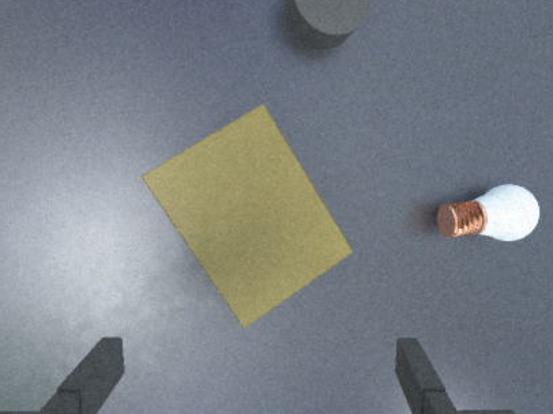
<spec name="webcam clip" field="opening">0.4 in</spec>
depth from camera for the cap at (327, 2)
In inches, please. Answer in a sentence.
The camera is 12 in from the cap at (327, 2).
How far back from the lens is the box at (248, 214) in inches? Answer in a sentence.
It's 11.9 in away.
